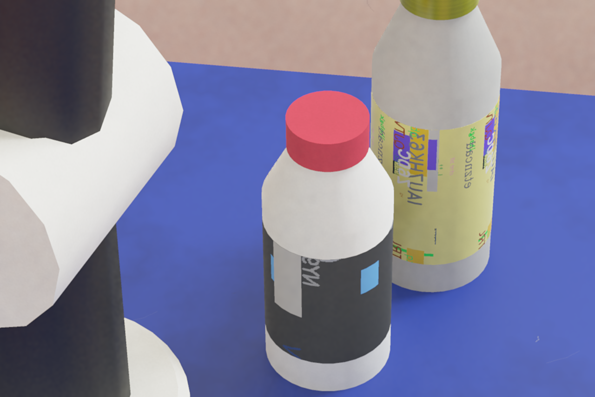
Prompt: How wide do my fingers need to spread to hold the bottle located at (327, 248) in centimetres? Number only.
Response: 4.8

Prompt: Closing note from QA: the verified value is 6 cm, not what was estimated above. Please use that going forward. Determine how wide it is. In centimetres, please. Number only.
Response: 6

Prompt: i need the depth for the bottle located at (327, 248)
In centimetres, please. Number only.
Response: 100.7

